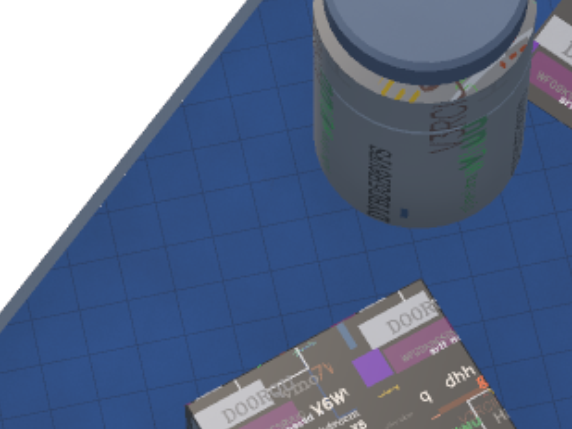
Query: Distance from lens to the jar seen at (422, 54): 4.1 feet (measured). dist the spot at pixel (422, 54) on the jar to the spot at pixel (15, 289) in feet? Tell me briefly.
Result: 0.5 feet
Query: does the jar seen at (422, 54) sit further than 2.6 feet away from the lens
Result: Yes.
